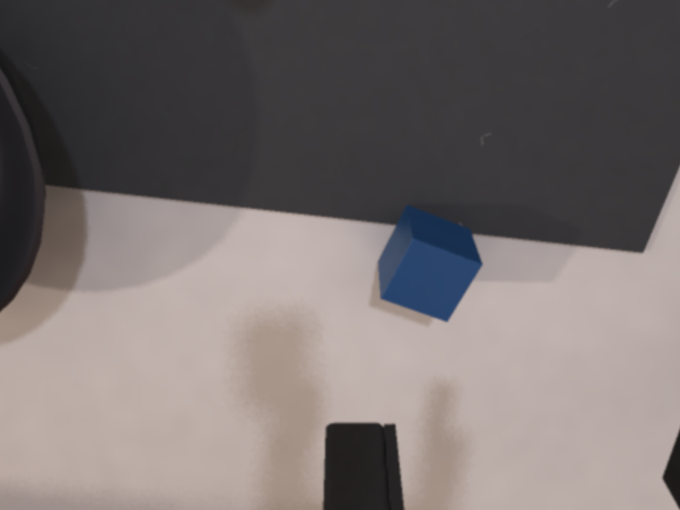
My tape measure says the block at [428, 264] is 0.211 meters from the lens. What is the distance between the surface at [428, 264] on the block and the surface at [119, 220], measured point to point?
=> 0.118 meters
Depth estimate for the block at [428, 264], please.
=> 0.211 meters
